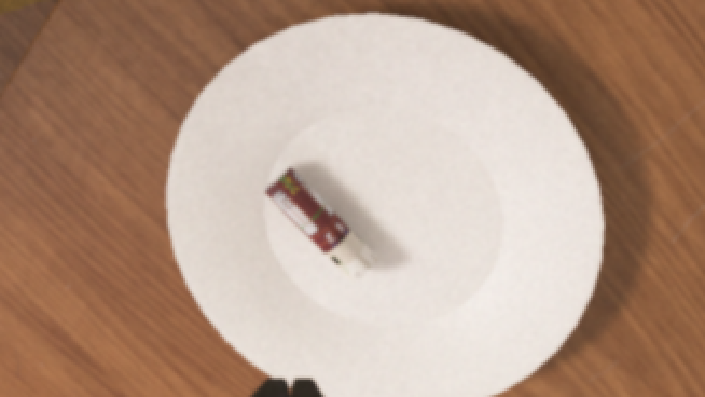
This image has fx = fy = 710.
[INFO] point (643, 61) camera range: 23.8 centimeters.
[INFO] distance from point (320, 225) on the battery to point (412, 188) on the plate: 3.8 centimeters.
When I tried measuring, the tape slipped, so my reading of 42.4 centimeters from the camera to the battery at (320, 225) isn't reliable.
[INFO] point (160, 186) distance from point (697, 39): 22.2 centimeters.
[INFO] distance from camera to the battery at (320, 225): 27.1 centimeters.
